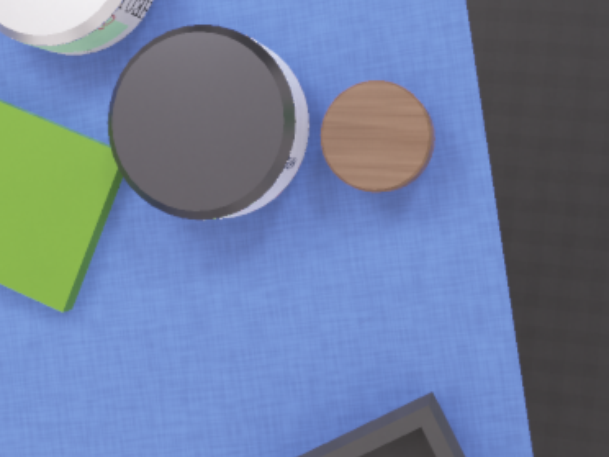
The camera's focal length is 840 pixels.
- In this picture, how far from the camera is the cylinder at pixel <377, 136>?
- 35.8 cm.
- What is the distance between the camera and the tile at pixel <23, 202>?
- 41.1 cm.
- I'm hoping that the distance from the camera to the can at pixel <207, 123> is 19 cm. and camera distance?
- 36.1 cm.
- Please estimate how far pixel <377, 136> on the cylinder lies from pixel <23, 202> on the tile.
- 17.5 cm.
